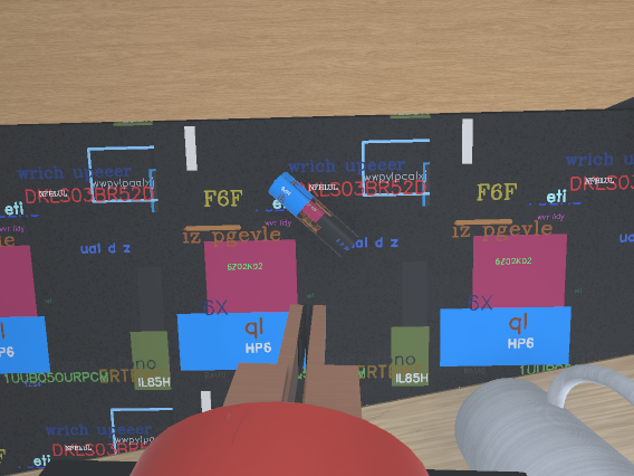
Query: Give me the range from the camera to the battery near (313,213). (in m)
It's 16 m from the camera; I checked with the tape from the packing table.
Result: About 0.211 m, going by the photo. Is 16 m a typo?
